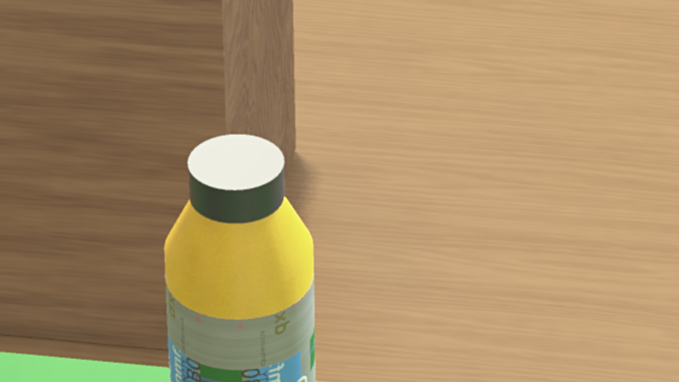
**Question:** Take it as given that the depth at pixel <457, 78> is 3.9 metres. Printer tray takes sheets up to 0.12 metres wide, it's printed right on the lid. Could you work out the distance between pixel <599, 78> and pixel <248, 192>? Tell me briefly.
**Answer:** Straight line: 2.37 metres.

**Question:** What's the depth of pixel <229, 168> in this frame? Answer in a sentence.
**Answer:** The camera is 1.56 metres from pixel <229, 168>.

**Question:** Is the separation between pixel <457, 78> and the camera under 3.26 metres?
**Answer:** no

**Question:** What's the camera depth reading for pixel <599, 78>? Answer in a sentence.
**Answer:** The camera is 3.9 metres from pixel <599, 78>.

